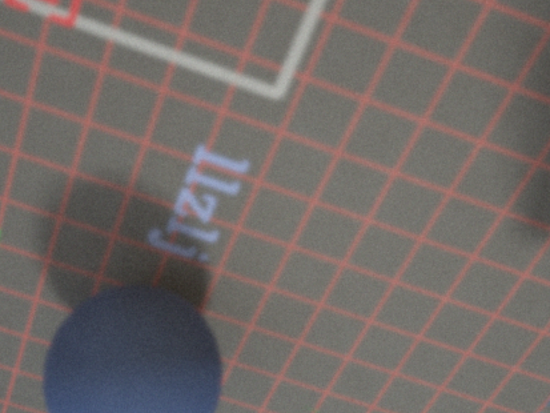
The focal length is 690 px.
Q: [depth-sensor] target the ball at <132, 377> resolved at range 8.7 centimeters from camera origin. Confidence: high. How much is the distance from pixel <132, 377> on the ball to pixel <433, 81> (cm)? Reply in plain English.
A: The 3D distance between pixel <132, 377> on the ball and pixel <433, 81> comes to 5.4 centimeters.
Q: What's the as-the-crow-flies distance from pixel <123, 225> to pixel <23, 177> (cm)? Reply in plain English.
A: In the real scene, pixel <123, 225> and pixel <23, 177> are separated by 1.6 centimeters, point to point.
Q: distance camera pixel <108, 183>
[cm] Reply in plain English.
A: Pixel <108, 183> has a depth from the camera of 9.7 centimeters.
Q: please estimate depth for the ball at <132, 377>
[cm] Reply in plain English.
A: The camera sees the ball at <132, 377> at a depth of 8.7 centimeters.
